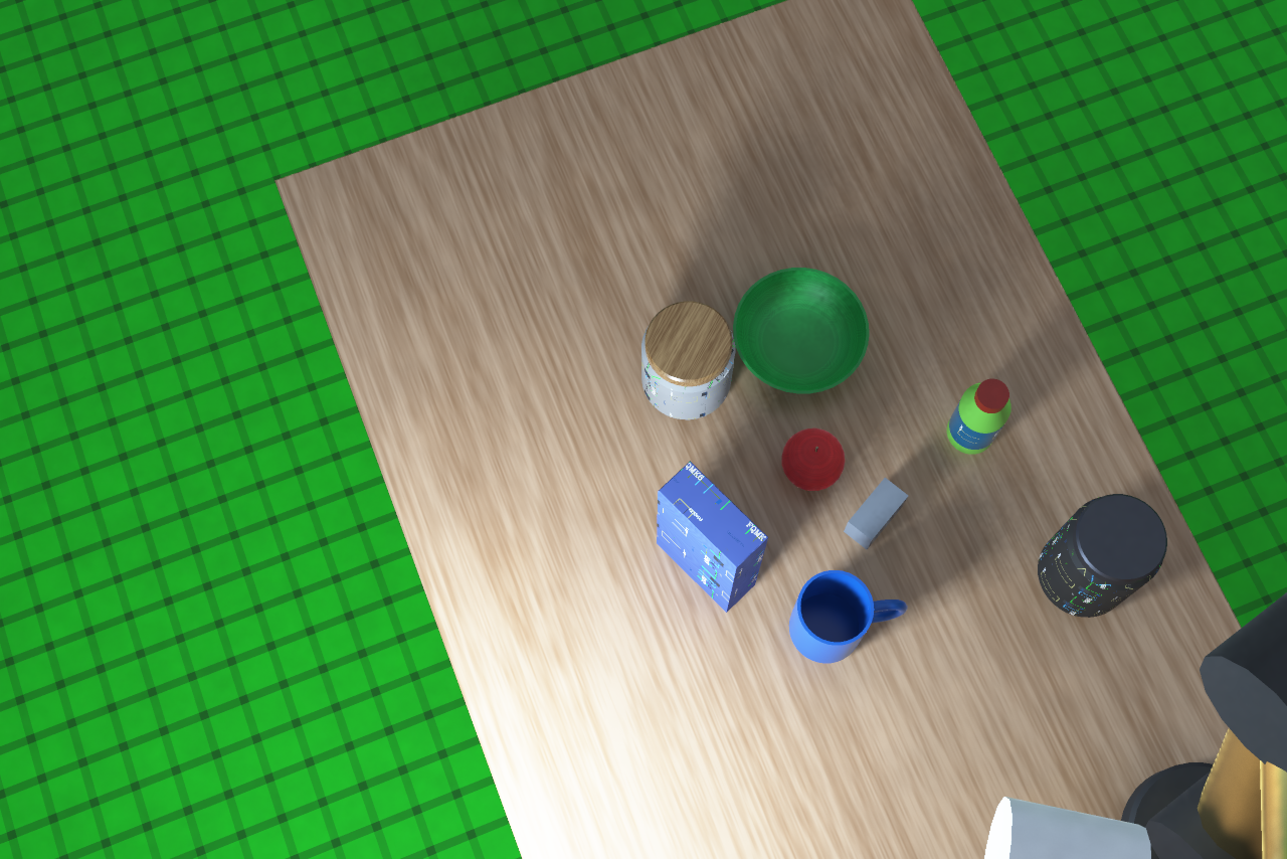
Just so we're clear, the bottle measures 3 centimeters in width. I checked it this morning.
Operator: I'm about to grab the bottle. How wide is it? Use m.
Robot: 0.03
